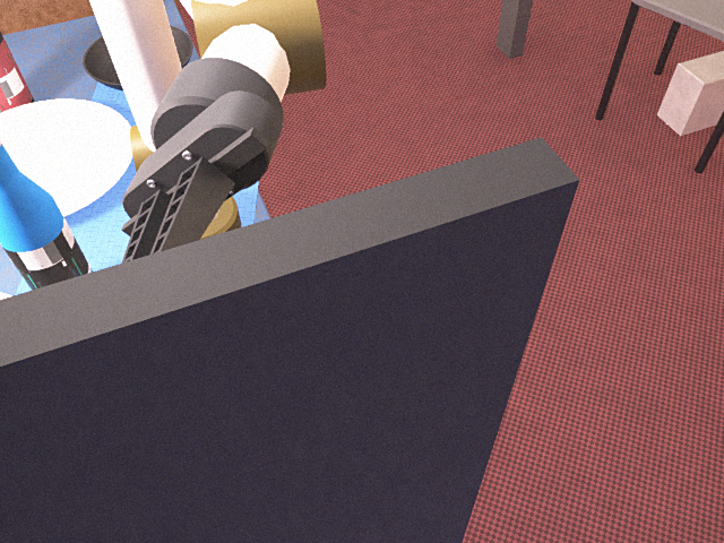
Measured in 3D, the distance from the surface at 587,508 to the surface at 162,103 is 55.2 inches.
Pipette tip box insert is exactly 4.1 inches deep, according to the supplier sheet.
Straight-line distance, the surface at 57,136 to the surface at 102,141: 2.7 inches.
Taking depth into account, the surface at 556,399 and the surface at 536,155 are 60.7 inches apart.
